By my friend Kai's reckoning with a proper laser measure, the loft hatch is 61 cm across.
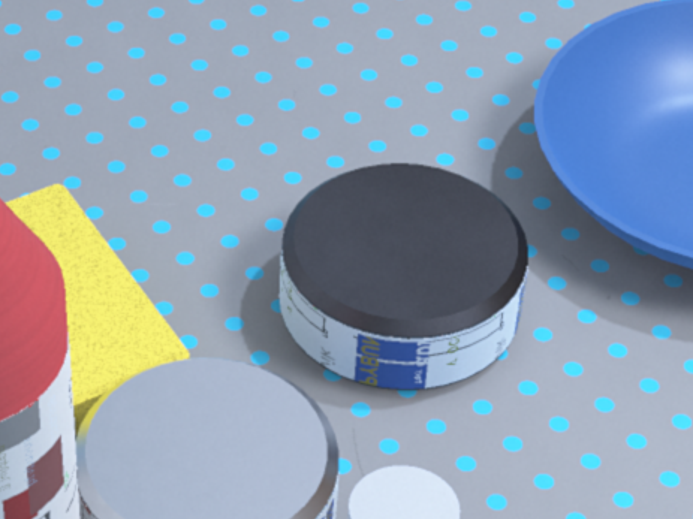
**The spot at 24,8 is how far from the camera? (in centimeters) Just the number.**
92.6

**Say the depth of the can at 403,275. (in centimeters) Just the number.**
77.8

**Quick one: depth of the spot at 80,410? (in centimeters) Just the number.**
74.9

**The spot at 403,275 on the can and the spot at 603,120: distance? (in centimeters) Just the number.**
13.8

